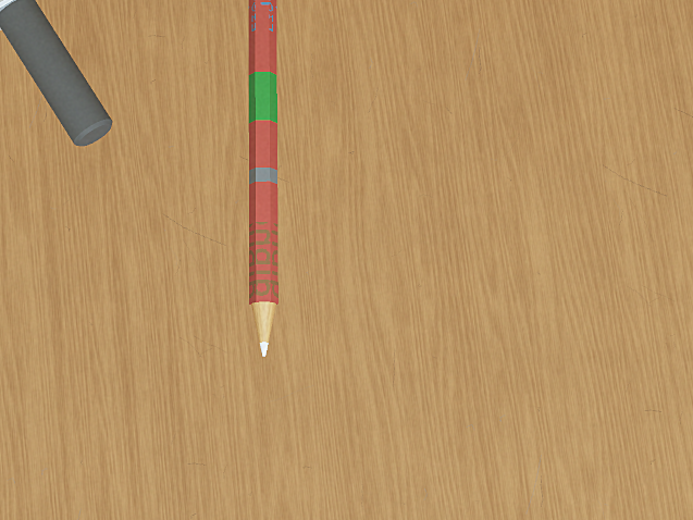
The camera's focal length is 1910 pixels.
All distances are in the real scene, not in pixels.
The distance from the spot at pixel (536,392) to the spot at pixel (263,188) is 1.014 m.
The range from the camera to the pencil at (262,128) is 0.553 m.
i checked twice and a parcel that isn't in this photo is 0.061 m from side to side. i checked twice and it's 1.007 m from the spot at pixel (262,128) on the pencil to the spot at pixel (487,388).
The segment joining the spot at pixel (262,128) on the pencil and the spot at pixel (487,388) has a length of 1.007 m.
